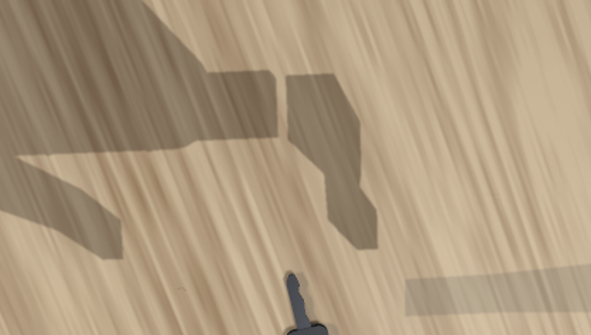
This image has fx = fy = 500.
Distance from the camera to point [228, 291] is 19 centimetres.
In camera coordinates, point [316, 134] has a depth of 19.2 centimetres.
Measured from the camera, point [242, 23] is 19.1 centimetres away.
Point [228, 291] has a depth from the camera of 19 centimetres.
